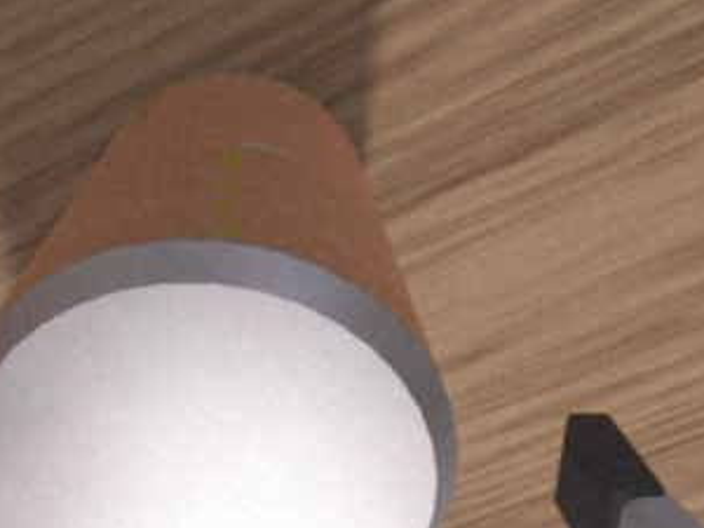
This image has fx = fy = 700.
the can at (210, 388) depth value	94 mm.
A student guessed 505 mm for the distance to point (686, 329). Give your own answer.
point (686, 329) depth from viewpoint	236 mm.
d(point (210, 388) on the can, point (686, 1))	163 mm.
